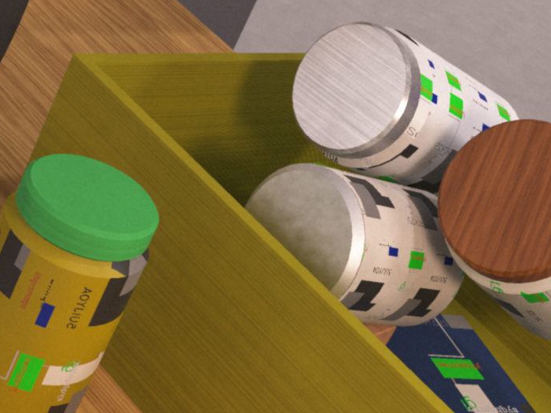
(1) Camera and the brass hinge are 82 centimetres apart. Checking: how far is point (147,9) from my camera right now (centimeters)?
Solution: The depth is 113.9 centimetres.
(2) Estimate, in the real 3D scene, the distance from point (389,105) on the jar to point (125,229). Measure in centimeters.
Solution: 17.5 centimetres
